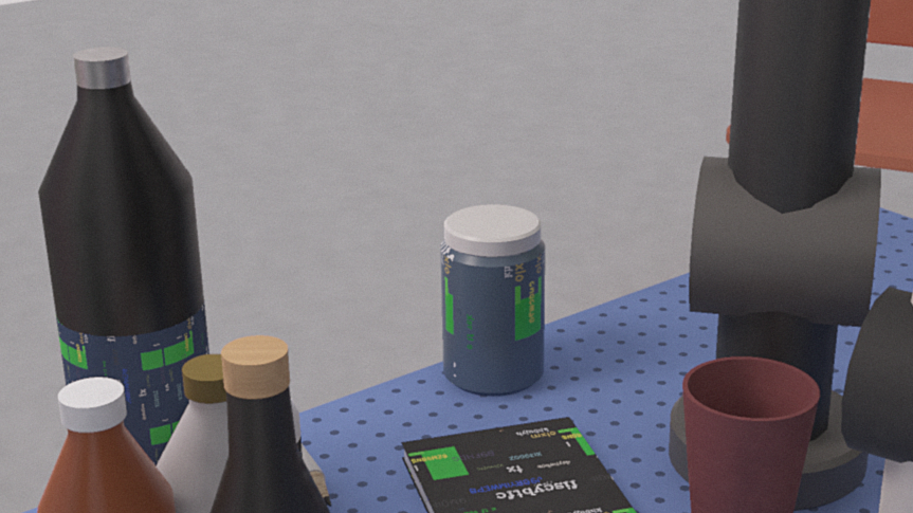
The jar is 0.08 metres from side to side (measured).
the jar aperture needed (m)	0.08
